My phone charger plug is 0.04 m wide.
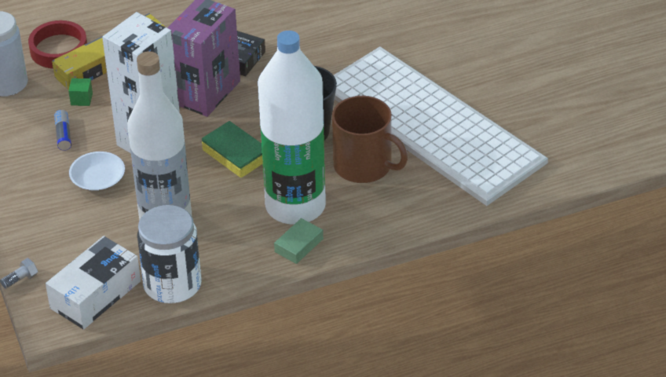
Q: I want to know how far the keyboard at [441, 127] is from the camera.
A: approx. 2.8 m
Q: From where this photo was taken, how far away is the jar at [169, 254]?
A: approx. 2.5 m
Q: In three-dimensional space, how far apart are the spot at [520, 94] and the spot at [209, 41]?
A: approx. 0.49 m
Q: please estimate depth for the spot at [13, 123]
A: approx. 2.85 m
